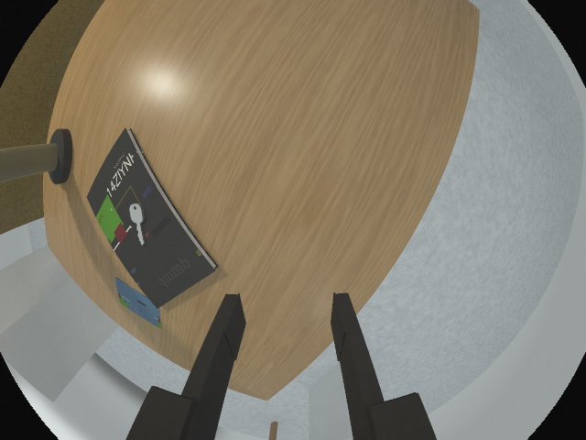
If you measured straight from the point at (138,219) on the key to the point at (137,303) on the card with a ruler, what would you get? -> 14.4 cm.
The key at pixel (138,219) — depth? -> 15.7 cm.
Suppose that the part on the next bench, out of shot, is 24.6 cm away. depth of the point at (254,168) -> 15.3 cm.
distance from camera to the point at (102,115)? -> 14 cm.
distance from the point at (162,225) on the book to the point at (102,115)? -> 17.5 cm.
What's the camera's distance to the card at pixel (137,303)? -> 20.5 cm.
